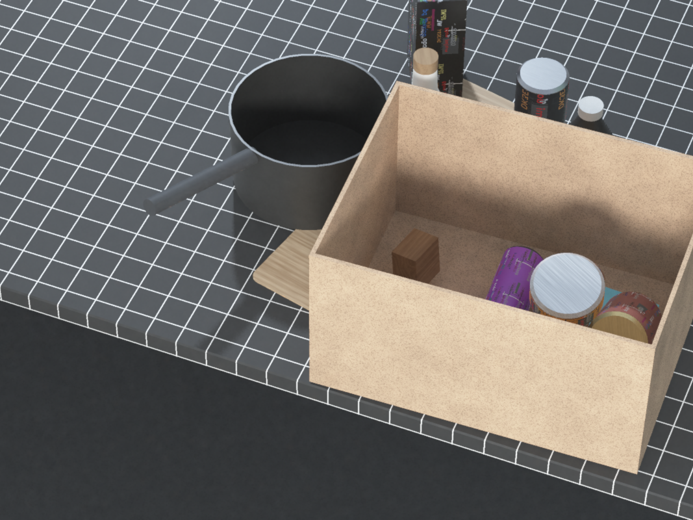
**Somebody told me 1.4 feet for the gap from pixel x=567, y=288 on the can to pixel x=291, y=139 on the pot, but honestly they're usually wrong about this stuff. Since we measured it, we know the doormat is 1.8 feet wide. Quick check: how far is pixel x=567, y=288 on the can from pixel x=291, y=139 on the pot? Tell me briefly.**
About 1.8 feet, straight-line.

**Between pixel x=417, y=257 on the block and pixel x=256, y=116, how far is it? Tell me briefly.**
~1.1 feet

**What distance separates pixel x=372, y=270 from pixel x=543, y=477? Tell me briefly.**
Straight line: 3.2 feet.

